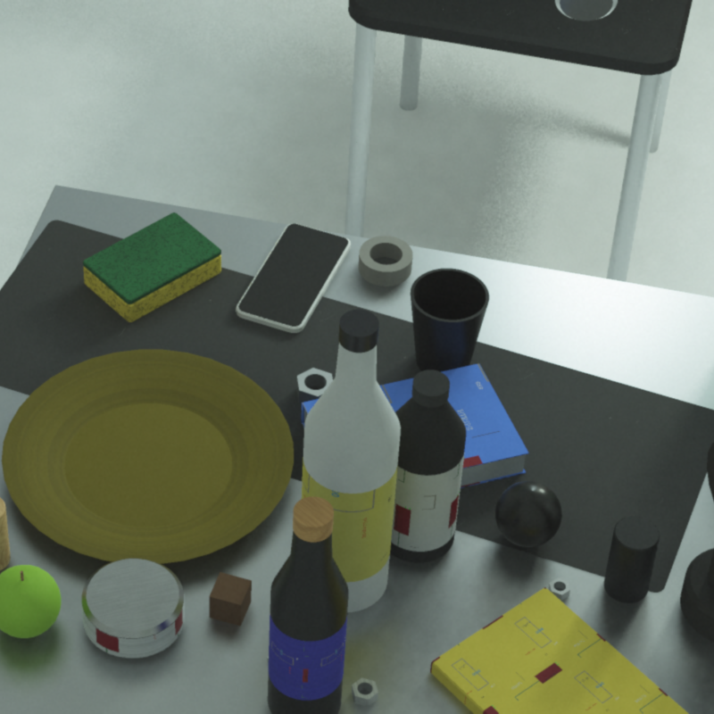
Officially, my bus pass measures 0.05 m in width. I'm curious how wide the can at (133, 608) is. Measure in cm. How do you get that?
Distance ≈ 183.2 cm
Edges: (82, 608), (184, 608)
Size in pixels = 184 - 82 = 102 px
Focal length ≈ 2230 px
True size = distance · size in pixels / focal length = 183.2 · 102 / 2230 = 8.4 cm
